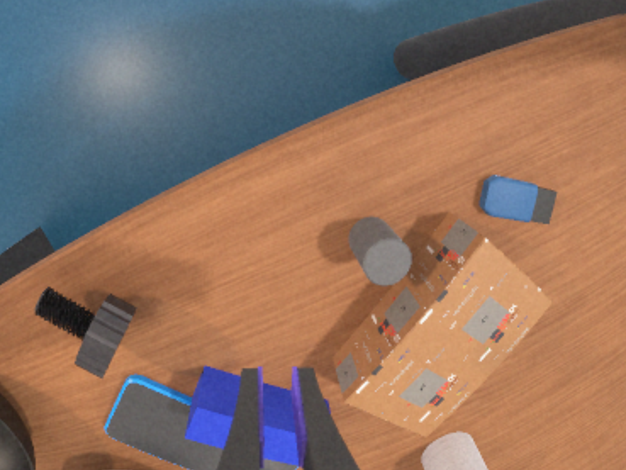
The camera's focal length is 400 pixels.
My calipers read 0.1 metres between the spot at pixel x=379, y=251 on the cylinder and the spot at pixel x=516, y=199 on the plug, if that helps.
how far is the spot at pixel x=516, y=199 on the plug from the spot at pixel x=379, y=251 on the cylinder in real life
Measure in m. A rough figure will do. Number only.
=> 0.1
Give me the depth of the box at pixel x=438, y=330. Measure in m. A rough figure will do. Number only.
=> 0.2
